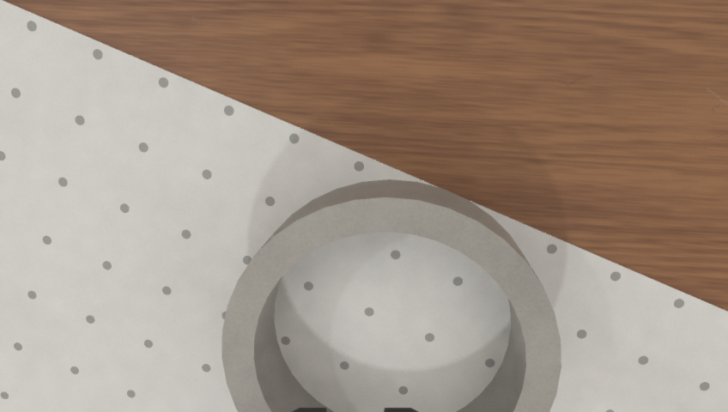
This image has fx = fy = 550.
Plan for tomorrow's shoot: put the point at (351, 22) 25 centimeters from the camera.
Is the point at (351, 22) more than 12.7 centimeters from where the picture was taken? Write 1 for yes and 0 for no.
1
